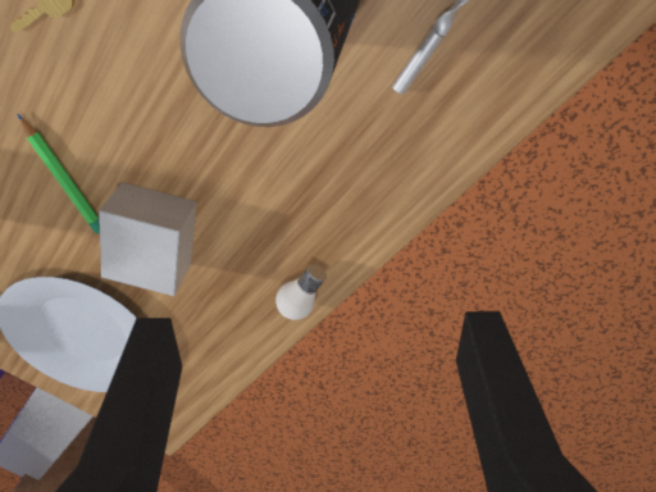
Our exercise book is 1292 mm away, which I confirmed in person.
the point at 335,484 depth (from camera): 2276 mm.
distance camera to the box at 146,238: 427 mm.
